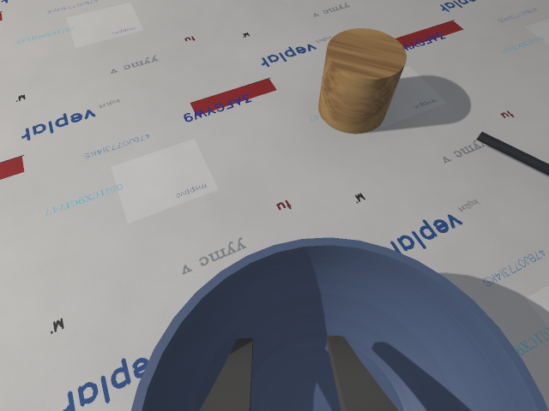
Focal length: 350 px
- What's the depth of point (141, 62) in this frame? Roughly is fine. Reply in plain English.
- The depth at point (141, 62) is 10 inches.
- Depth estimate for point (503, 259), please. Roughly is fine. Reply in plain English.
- Along the camera's viewing axis, point (503, 259) is 7 inches out.
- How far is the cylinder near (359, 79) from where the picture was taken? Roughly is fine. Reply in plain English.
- In camera coordinates, the cylinder near (359, 79) has a depth of 7 inches.
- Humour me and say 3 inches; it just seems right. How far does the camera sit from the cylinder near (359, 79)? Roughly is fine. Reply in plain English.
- The depth of the cylinder near (359, 79) is 7 inches.
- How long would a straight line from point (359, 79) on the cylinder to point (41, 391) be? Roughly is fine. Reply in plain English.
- The Euclidean distance from point (359, 79) on the cylinder to point (41, 391) measures 8 inches.
